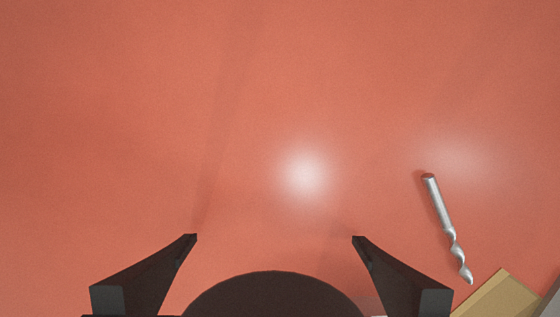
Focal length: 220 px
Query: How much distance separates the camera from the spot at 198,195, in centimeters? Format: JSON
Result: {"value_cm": 13}
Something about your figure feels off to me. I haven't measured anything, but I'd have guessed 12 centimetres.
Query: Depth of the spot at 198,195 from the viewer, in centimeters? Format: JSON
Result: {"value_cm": 13}
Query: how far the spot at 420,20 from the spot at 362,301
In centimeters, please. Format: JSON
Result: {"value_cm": 14.8}
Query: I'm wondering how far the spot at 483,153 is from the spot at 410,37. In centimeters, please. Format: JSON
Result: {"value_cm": 7.7}
